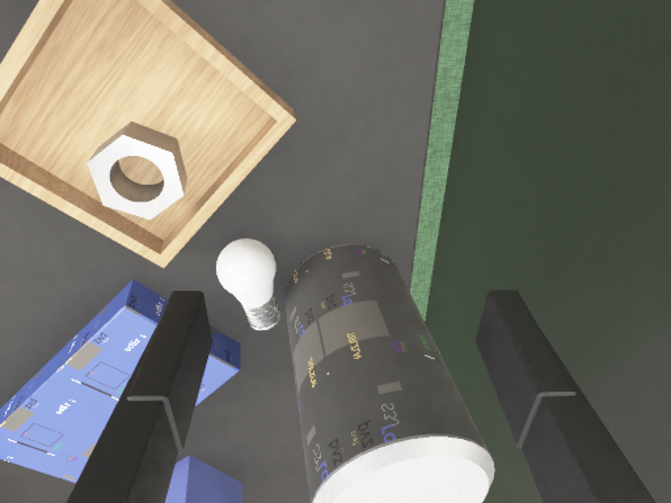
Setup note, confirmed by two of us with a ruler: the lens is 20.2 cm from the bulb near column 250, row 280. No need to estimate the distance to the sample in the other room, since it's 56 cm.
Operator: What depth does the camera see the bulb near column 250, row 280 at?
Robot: 20.2 cm.
